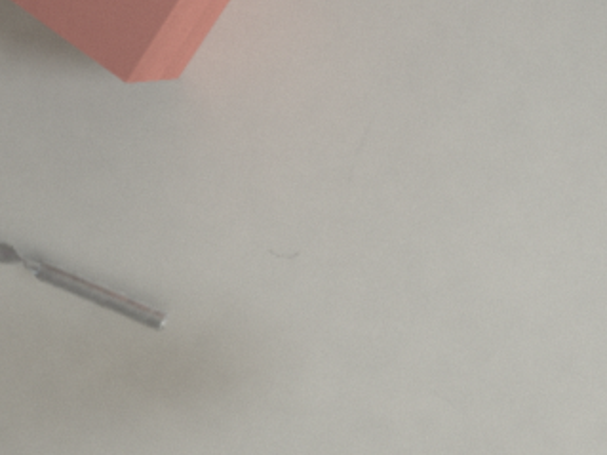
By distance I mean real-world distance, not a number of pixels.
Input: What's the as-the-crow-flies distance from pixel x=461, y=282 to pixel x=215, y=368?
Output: 2.4 in
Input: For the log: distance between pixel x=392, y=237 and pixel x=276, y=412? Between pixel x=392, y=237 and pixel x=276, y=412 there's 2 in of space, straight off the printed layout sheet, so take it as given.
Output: 2 in
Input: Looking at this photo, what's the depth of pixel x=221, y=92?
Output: 6.7 in
